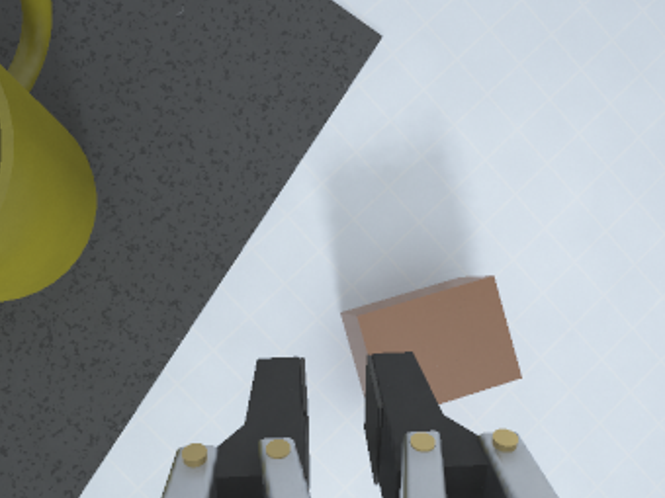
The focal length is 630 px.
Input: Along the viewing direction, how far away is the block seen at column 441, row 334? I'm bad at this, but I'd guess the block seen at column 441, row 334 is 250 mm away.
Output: 241 mm.
